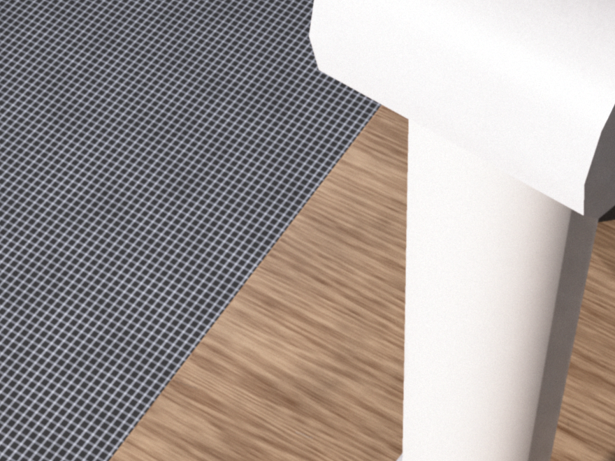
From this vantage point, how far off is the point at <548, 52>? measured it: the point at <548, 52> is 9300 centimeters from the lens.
Roughly 38.4 centimeters. The 9300 centimeters figure must have the wrong number or unit.
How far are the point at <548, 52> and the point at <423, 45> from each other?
3.5 centimeters
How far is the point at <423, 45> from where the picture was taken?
40.2 centimeters
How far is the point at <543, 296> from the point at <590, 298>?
53.8 centimeters
